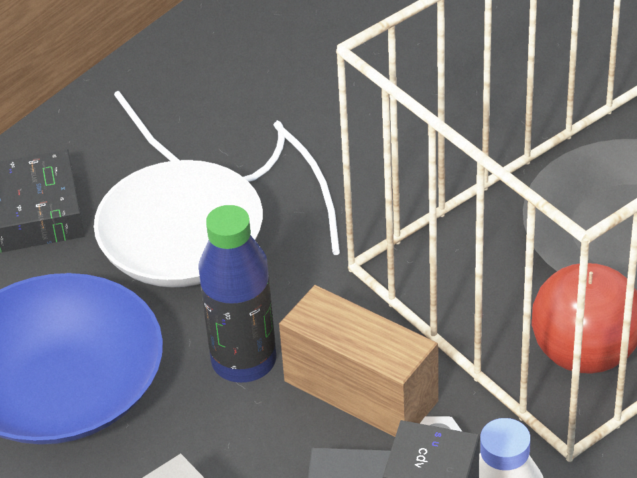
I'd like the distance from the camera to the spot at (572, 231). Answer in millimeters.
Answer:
around 1181mm
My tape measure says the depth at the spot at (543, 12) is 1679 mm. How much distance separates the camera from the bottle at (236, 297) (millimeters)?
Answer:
around 1333mm
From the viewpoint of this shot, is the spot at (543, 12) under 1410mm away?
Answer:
nope
